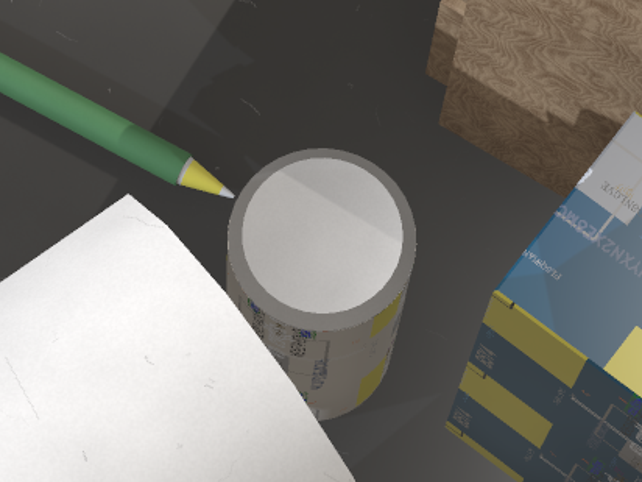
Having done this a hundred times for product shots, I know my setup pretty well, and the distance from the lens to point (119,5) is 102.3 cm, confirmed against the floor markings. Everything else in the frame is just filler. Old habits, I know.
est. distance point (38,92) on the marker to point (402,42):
12.1 cm
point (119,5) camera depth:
102.3 cm
